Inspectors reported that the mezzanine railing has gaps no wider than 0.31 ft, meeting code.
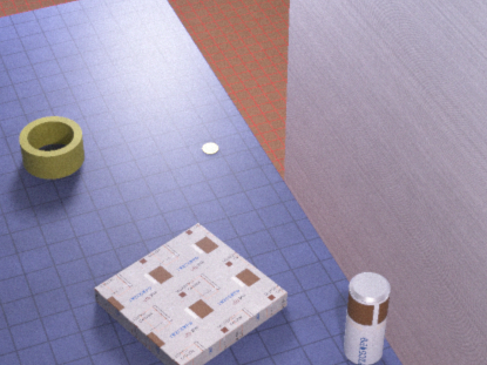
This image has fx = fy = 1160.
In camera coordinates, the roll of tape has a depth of 6 ft.
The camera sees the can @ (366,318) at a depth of 5 ft.
